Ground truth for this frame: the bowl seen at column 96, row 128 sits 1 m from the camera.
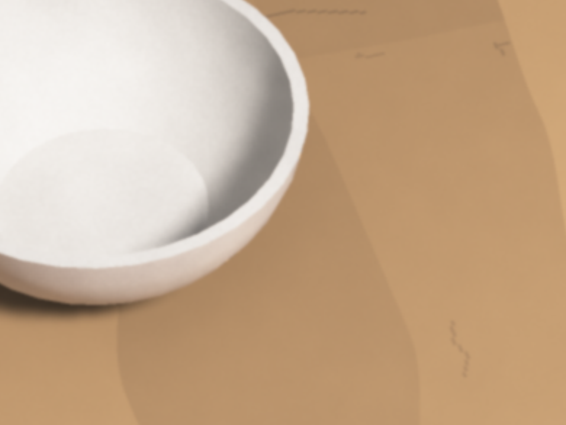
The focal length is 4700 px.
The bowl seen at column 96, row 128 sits 1 m from the camera.
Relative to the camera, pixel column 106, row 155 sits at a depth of 0.995 m.
